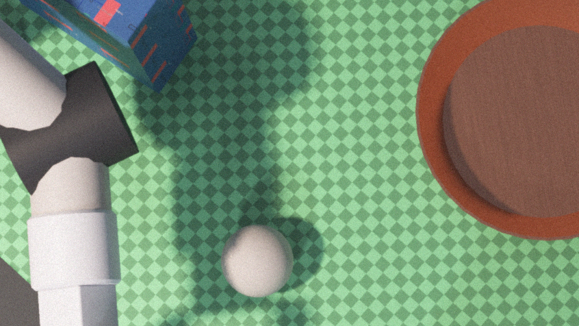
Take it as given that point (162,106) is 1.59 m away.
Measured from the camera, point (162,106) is 1.59 m away.
